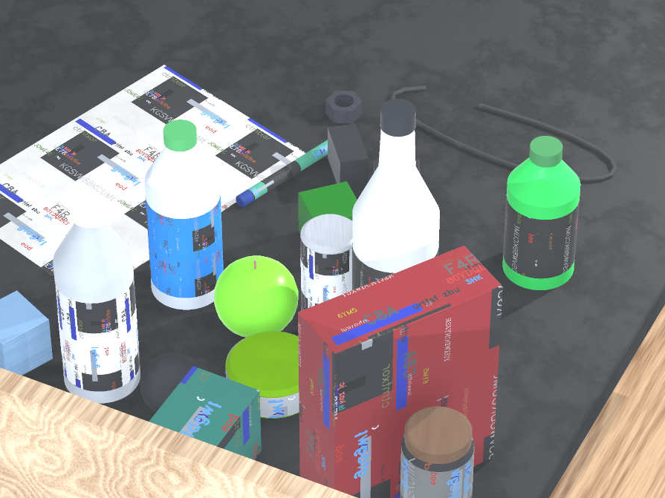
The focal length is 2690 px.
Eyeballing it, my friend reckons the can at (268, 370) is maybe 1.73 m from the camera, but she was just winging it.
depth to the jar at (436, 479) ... 2.23 m
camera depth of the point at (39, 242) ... 2.59 m
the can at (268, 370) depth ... 2.41 m
